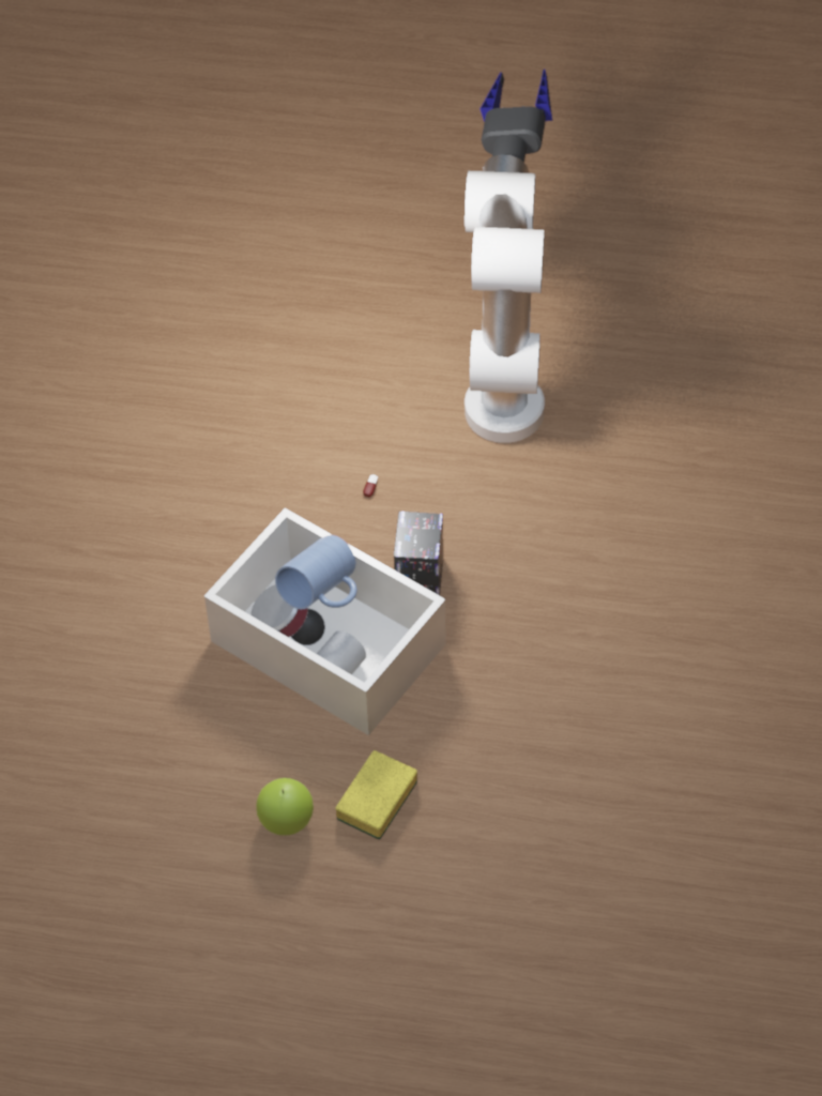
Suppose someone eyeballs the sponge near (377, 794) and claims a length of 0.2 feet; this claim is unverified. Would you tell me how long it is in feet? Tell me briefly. 0.4 feet end to end.
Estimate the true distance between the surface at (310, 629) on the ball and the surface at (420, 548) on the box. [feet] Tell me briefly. About 0.7 feet apart.
